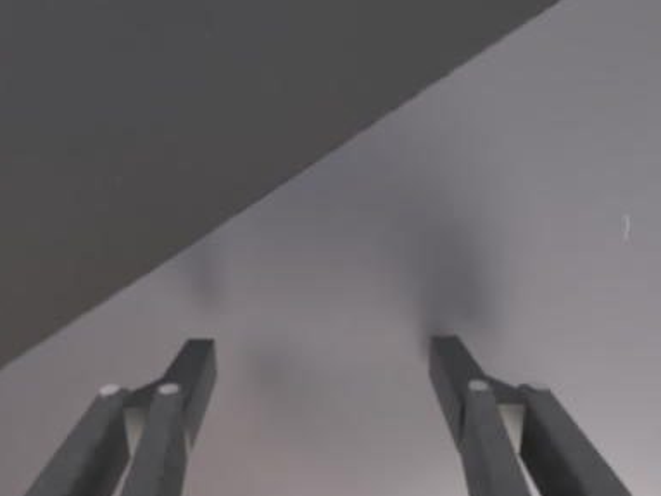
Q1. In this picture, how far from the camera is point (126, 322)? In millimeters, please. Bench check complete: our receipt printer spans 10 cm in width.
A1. 203 mm

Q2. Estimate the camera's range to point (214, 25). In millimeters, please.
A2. 1133 mm

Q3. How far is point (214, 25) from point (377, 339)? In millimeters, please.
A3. 1121 mm

